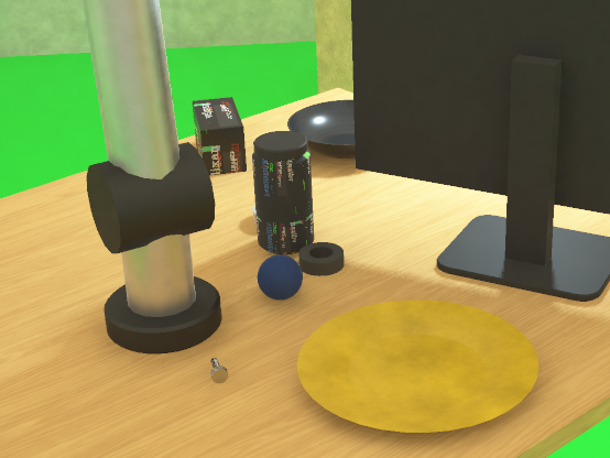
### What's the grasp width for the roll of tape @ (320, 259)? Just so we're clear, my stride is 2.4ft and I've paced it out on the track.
Roughly 0.2ft.

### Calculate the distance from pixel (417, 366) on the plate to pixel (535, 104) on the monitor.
Roughly 1.2ft.

